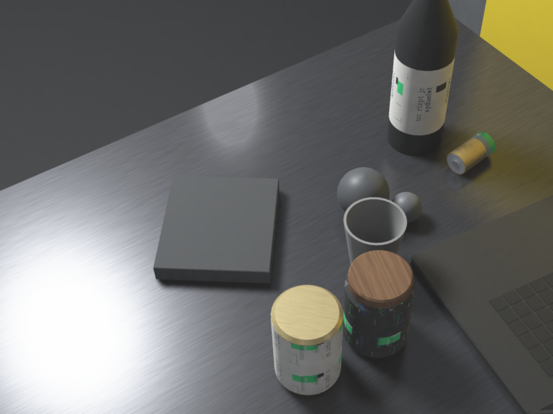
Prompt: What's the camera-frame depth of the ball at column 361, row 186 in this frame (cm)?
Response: Depth: 100.5 cm.

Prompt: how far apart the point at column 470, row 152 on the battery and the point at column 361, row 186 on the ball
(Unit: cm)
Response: Around 17.8 cm, point to point.

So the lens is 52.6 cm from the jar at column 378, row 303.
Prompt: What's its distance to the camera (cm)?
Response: 52.6 cm from the camera.

